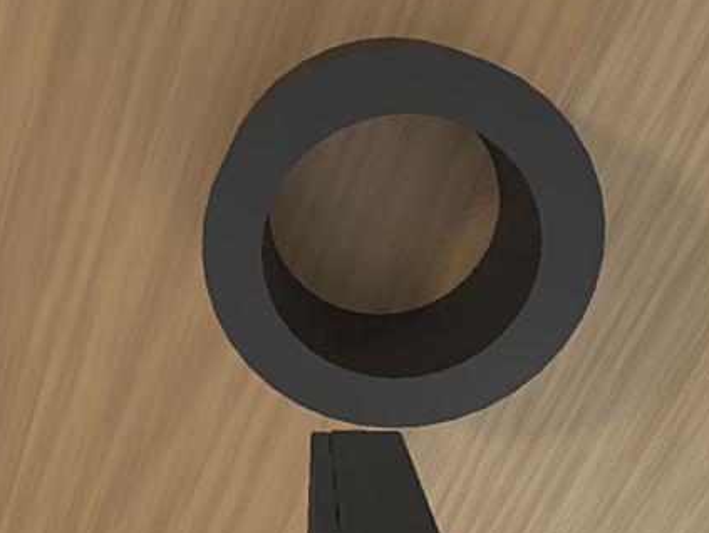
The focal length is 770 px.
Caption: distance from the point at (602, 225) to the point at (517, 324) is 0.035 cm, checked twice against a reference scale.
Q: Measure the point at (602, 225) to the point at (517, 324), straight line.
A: About 0.035 meters, going by the photo. Is 0.035 cm a typo?
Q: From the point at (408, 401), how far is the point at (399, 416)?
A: About 0.006 meters.
